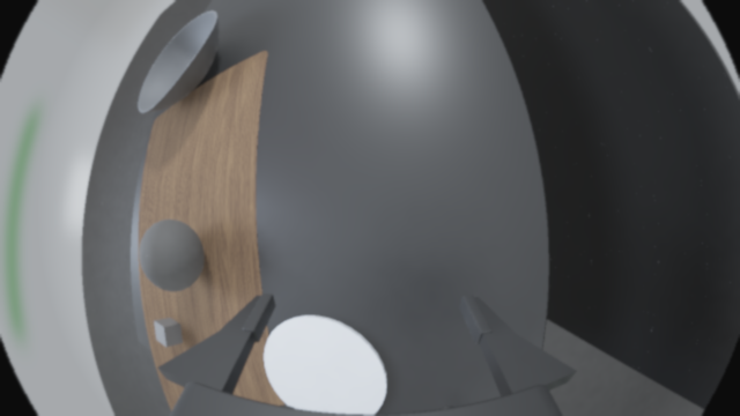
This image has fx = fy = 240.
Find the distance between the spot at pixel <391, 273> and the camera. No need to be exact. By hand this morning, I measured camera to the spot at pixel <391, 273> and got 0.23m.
0.23m
